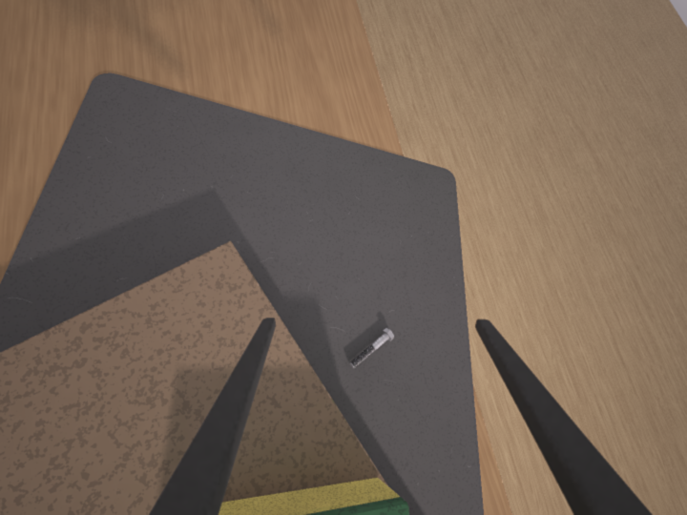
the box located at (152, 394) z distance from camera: 14.3 centimeters
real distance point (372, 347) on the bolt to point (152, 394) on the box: 12.7 centimeters
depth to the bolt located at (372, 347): 20.3 centimeters
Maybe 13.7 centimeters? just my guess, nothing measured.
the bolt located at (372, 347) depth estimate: 20.3 centimeters
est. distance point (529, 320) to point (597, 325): 38.1 centimeters
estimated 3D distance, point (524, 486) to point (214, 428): 124.3 centimeters
